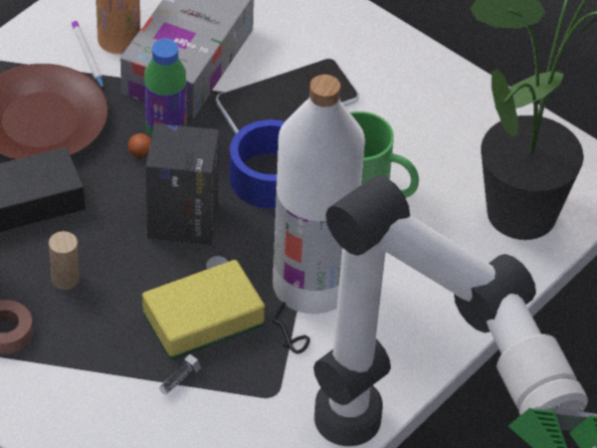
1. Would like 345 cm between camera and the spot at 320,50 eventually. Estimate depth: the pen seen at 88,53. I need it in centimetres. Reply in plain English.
I'd estimate 269 cm.
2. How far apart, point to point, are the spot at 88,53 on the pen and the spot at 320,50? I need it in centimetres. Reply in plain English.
My estimate is 28 cm.
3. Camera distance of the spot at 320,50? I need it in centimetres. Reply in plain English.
It's roughly 272 cm from the lens.
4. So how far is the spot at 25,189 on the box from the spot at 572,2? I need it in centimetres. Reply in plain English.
Looks like 69 cm.
